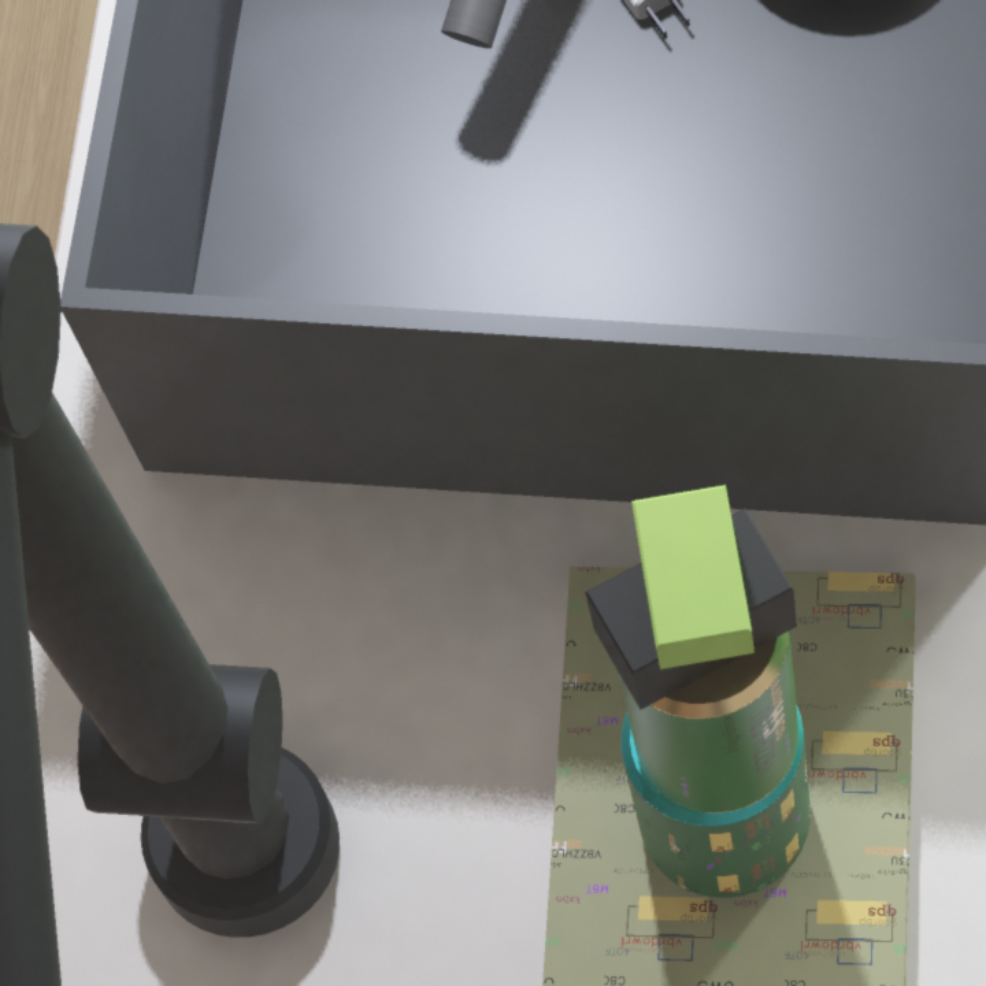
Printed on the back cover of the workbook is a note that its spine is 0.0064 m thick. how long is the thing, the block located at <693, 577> About 0.06 m
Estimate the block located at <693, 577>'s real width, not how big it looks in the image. About 0.03 m
